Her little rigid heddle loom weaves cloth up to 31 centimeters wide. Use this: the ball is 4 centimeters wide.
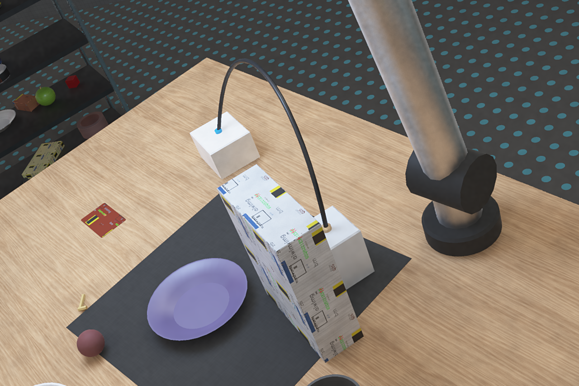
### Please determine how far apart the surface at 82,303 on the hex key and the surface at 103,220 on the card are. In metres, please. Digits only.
0.213

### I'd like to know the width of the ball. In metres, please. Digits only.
0.04

